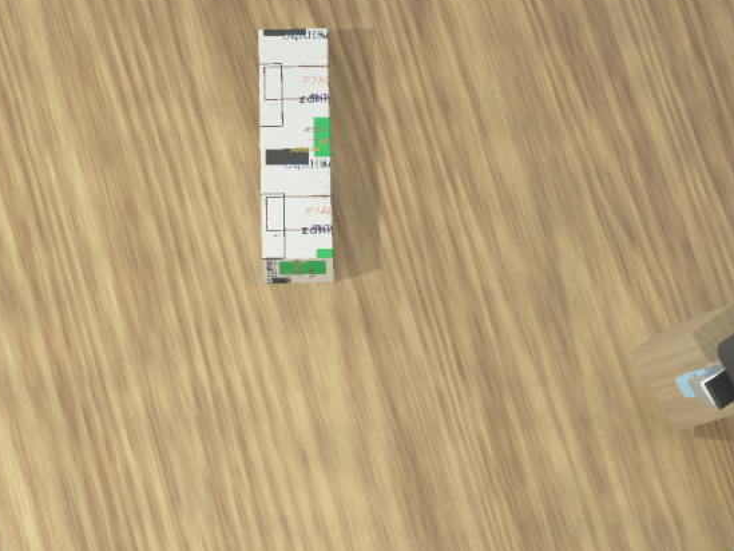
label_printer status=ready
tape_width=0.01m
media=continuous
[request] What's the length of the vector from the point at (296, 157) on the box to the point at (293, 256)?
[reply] 0.08m.
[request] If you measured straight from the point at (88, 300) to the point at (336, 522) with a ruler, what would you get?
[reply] 0.25m.
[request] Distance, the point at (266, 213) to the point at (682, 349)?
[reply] 0.33m.
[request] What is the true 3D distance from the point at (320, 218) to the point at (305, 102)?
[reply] 0.1m.
